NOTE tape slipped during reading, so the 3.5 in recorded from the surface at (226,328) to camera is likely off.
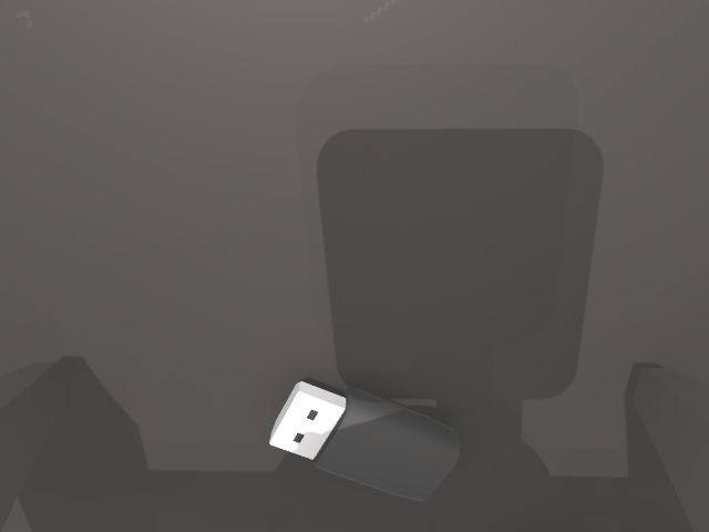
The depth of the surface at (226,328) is 3.8 in.
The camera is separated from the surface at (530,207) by 3.3 in.
